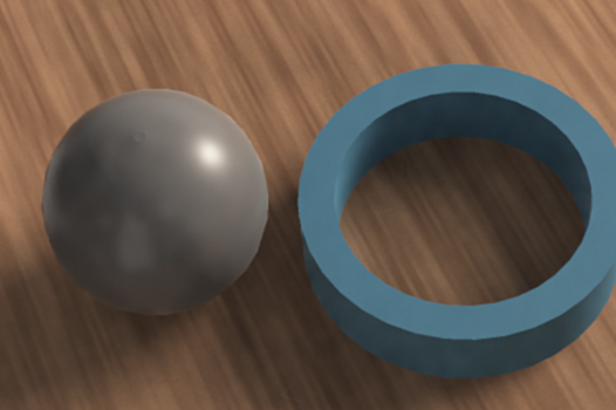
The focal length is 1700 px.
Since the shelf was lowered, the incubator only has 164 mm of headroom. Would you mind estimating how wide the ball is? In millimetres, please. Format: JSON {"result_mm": 65}
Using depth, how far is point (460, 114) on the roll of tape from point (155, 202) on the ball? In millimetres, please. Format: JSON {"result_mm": 118}
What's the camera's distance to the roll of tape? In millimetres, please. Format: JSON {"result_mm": 536}
